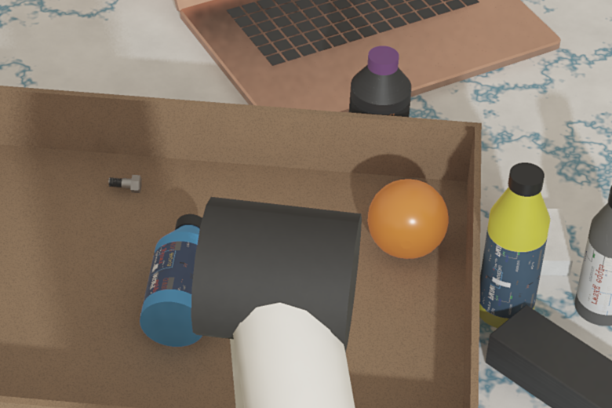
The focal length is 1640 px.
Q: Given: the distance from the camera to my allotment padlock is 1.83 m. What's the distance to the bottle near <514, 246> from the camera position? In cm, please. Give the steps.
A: Real size ≈ 5.2 cm
Edge pixels: (486, 241), (544, 250)
Size in pixels = √((544 - 486)² + (250 - 241)²) = 59 px
Distance from the camera = focal length × real size / size in pixels = 1640 × 5.2 / 59 = 144.5 cm
